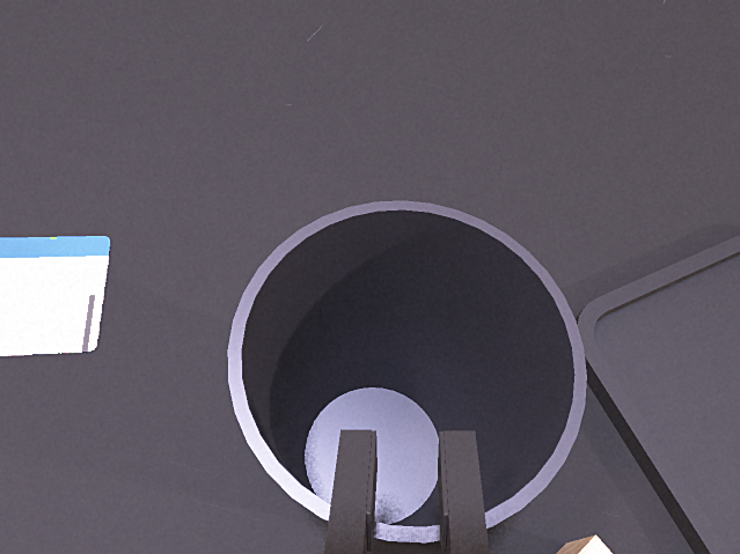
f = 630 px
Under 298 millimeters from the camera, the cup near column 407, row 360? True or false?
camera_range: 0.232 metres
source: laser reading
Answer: True
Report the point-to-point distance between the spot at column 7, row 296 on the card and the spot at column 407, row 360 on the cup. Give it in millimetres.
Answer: 167 millimeters
